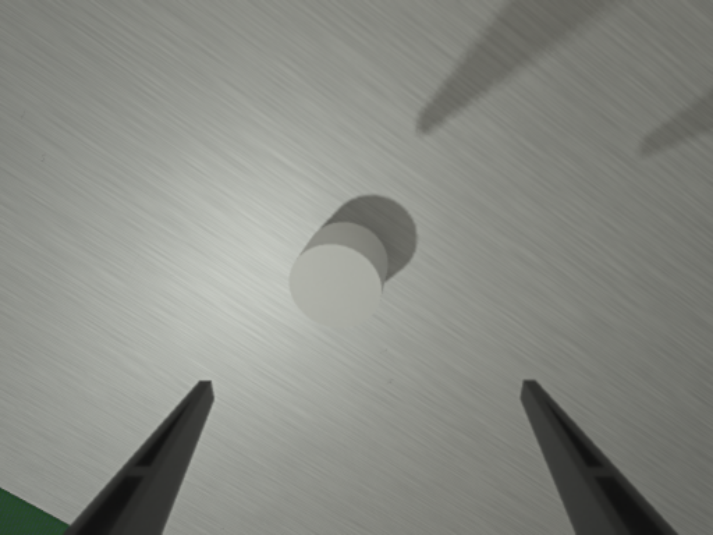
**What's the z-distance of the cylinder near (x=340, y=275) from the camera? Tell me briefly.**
Around 0.173 meters.

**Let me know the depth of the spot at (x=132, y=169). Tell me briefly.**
Close to 0.196 meters.

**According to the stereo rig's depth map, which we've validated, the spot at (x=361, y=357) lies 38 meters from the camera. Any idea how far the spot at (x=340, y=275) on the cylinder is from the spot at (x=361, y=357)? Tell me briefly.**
Somewhere around 0.063 meters.

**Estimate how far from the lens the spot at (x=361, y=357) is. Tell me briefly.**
I think there's been a mix-up: it looks like 0.22 meters, not 38 meters.

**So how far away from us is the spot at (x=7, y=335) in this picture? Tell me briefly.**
Around 0.255 meters.

